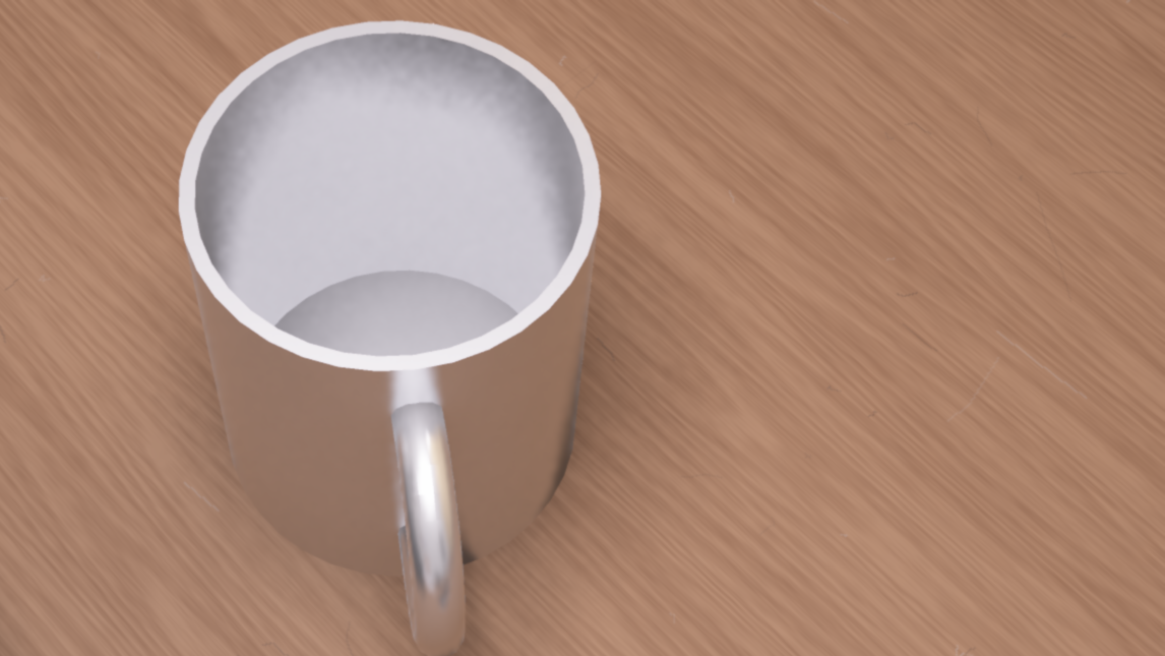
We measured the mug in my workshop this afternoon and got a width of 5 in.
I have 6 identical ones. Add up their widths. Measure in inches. 30 in
